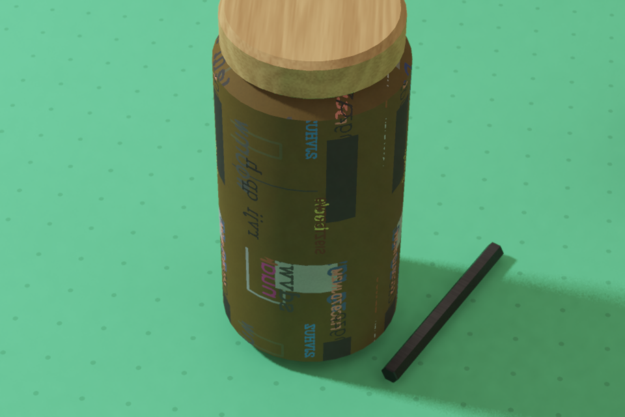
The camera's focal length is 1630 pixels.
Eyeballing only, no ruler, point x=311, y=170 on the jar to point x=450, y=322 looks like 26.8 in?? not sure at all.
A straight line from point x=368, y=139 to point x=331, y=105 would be 0.8 in long.
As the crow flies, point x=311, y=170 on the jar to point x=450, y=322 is 4.6 in.
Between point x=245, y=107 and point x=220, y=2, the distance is 1.4 in.
